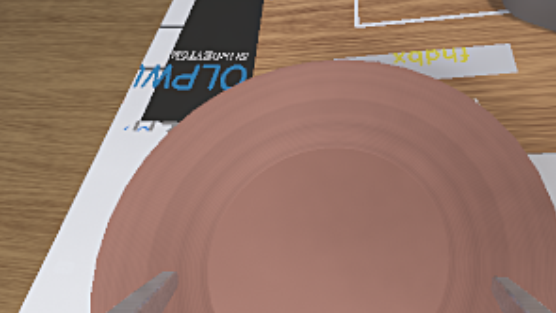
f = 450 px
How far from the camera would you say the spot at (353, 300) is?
Maybe 18 centimeters.

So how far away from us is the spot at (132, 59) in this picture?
The depth is 129.2 centimeters.

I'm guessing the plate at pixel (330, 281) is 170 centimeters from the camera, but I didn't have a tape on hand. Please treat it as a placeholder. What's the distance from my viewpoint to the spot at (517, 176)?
Roughly 16.9 centimeters from the viewpoint.

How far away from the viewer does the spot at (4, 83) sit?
136.4 centimeters, roughly.

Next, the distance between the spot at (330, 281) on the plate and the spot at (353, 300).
Somewhere around 1.2 centimeters.

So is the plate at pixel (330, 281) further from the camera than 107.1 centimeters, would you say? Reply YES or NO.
NO

